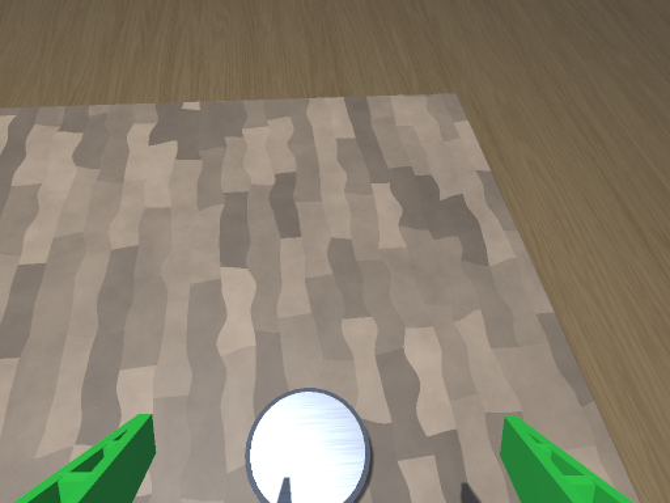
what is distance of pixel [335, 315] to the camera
38.6 cm
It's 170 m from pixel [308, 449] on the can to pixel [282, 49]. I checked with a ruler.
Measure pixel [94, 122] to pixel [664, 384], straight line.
132.7 cm
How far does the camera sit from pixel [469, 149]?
51.5 cm
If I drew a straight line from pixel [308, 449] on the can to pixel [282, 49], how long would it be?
Roughly 174.5 cm. The 170 m figure must have the wrong number or unit.
